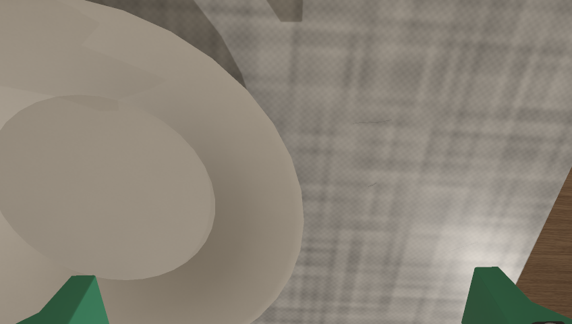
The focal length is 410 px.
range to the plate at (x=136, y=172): 14.1 centimetres
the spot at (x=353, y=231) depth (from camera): 16 centimetres
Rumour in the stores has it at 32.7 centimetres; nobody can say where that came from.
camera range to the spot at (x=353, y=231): 16 centimetres
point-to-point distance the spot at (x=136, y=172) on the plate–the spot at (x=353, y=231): 8.3 centimetres
